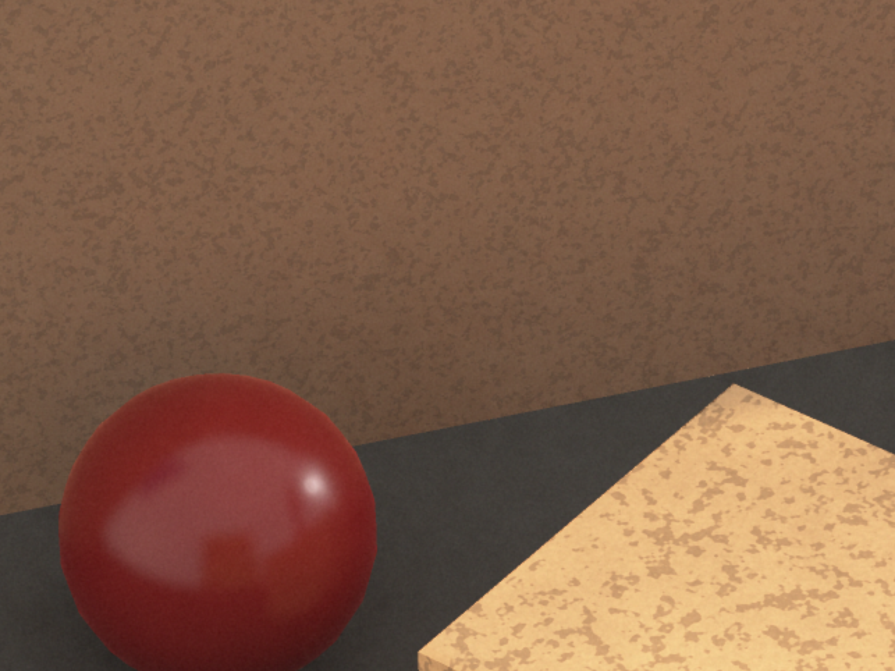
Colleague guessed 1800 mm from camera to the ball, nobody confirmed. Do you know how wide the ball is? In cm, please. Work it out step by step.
Depth ≈ 81.1 cm
Edges: (85, 444), (349, 620)
Apparent span = √((349 − 85)² + (620 − 444)²) = 317 px
Focal length ≈ 6110 px
Real span = depth × apparent span / focal length = 81.1 × 317 / 6110 = 4.2 cm
